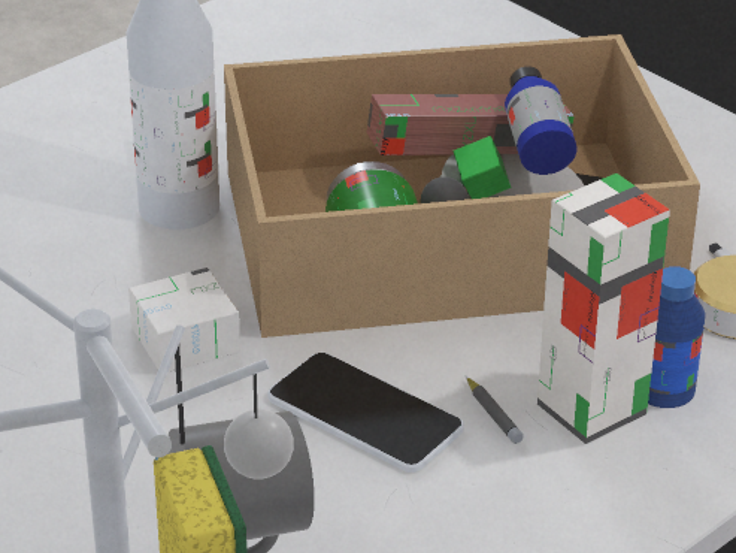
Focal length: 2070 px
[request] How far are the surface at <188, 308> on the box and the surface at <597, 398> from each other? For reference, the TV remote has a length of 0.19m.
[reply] 0.35m
